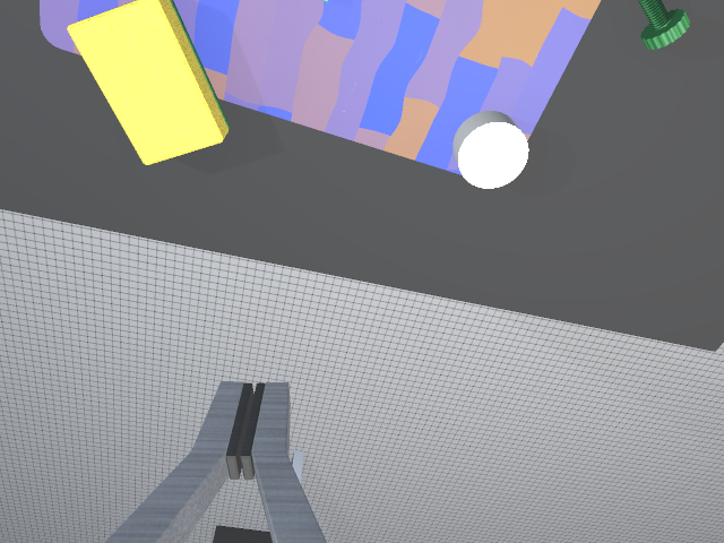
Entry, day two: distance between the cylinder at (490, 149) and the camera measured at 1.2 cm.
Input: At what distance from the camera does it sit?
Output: About 40.1 cm, going by the photo. Is 1.2 cm a typo?
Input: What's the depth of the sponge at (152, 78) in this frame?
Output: 36.7 cm from the camera.
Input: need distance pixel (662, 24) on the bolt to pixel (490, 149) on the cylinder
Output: Around 13.8 cm.
